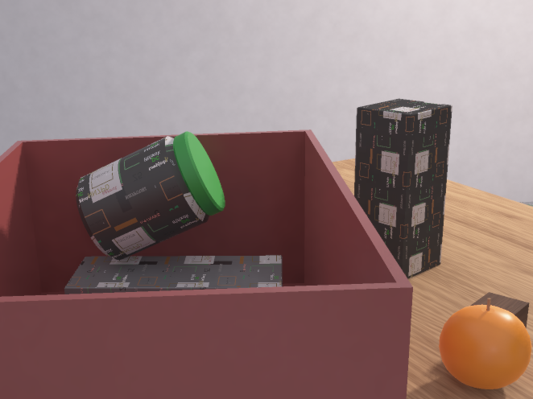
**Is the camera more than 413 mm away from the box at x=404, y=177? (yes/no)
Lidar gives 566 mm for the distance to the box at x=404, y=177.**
Yes

